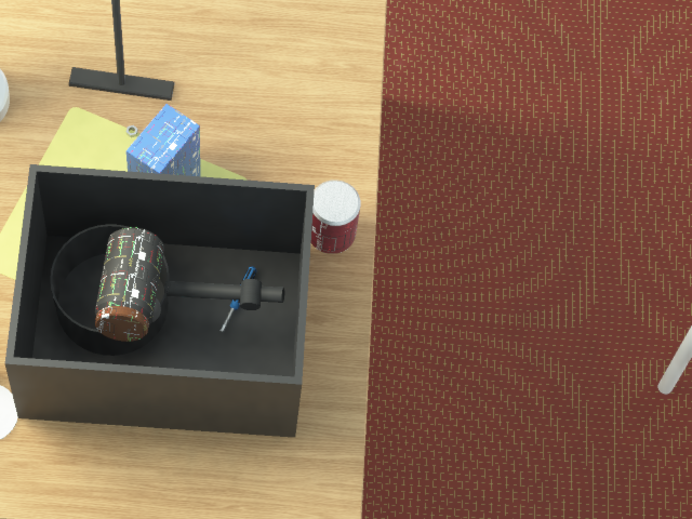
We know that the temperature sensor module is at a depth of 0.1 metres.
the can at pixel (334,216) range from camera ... 3.05 metres
